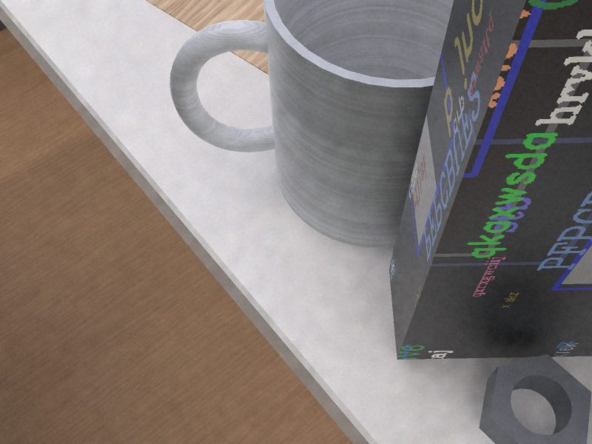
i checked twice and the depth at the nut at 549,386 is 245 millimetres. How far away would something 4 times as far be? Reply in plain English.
Going by the figure you gave, it's 980 millimetres.
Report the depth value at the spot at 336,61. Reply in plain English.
303 millimetres.
